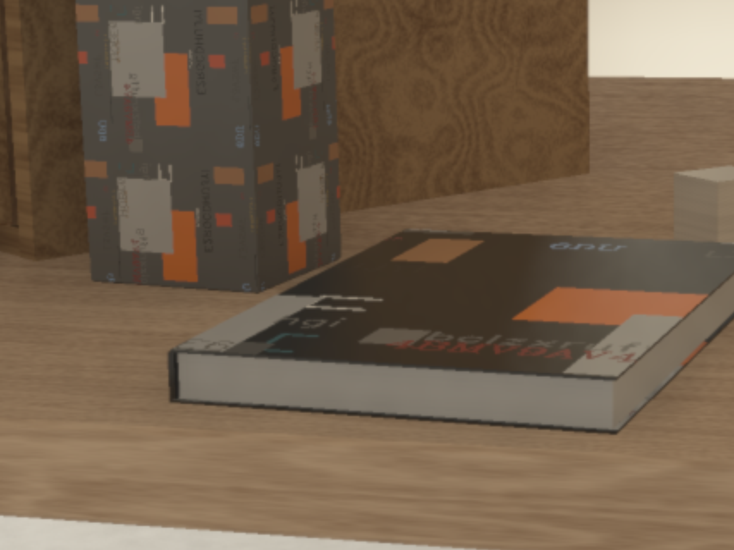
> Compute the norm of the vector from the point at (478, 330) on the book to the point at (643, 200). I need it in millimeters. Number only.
329
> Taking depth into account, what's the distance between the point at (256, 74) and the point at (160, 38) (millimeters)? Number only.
38
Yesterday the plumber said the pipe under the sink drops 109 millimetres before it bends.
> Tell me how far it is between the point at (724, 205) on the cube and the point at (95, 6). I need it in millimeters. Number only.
249
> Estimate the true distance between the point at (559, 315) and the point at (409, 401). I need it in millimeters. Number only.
74
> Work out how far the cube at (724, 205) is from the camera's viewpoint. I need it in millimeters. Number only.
881
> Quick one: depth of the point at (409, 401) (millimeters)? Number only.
658
